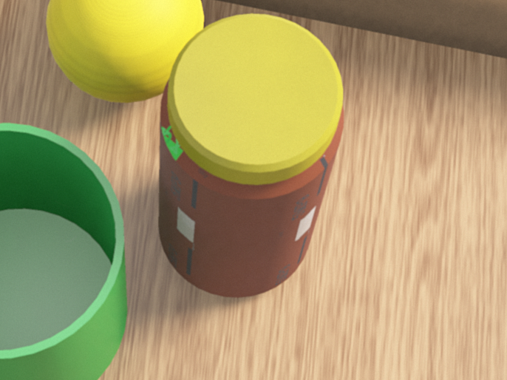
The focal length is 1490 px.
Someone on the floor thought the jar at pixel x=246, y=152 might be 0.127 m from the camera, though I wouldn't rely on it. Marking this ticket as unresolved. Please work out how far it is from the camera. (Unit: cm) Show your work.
Actual size ≈ 6.2 cm
Edges: (160, 154), (335, 157)
Size in the image = √((335 - 160)² + (157 - 154)²) = 175 px
Depth = focal length · actual size / size in the image = 1490 · 6.2 / 175 = 52.8 cm
